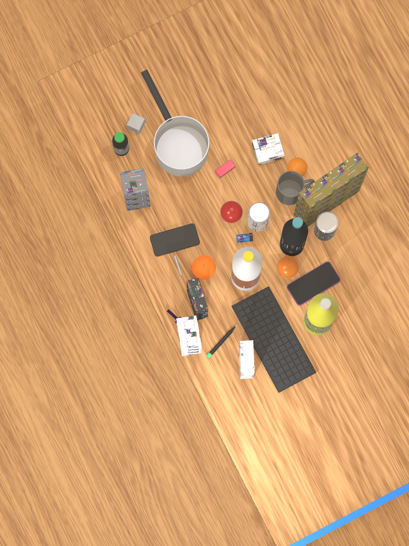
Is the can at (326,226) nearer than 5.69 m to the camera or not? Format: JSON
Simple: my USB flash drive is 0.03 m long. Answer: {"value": true}
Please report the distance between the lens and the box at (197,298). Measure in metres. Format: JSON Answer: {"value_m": 4.55}
